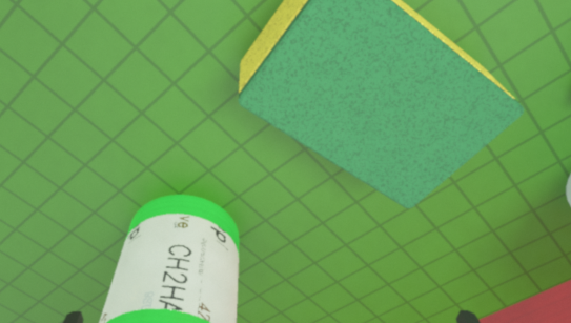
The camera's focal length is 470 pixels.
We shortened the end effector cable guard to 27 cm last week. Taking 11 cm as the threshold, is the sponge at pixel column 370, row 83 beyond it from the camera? Yes.
